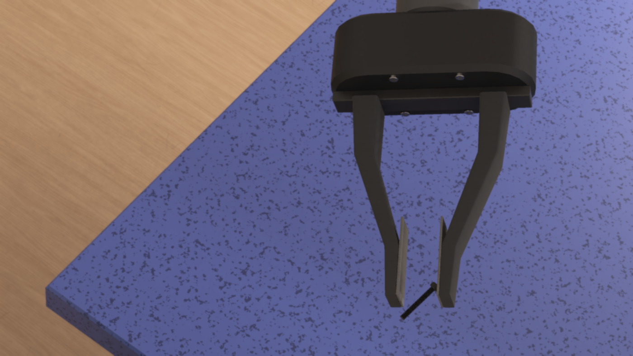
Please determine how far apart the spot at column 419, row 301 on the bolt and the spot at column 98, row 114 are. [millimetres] roughly 1471 millimeters
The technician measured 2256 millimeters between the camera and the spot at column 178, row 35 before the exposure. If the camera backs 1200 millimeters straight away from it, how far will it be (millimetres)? 3456 millimeters
